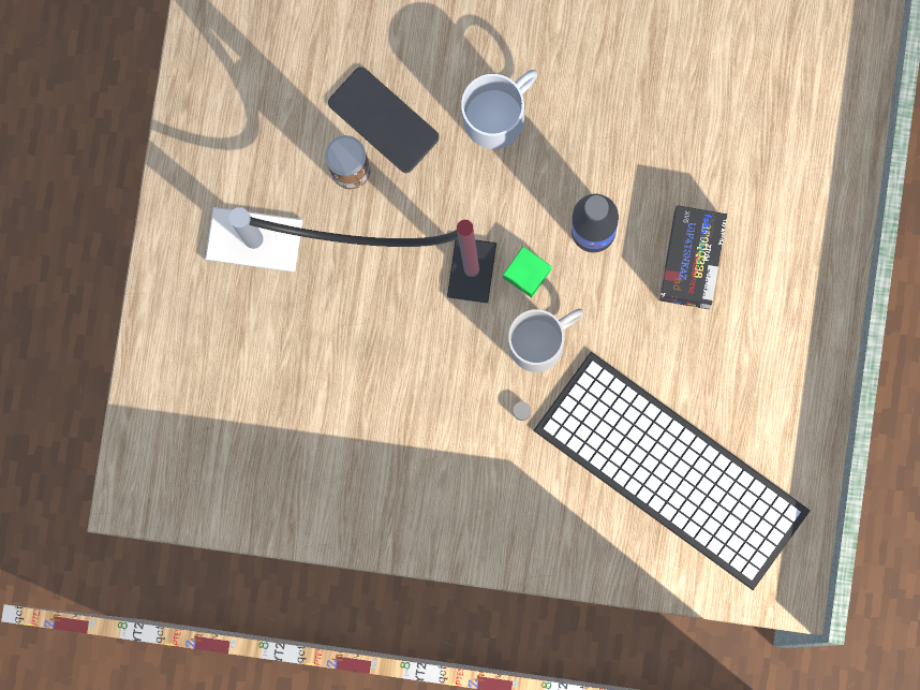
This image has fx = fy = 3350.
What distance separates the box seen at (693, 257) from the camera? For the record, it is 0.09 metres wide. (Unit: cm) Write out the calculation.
Physical span ≈ 9.0 cm (from the question)
Edge pixels: (667, 252), (719, 261)
Apparent span = √((719 − 667)² + (261 − 252)²) = 53 px
Distance = focal length × physical span ÷ apparent span = 3350 × 9.0 ÷ 53 = 568.9 cm
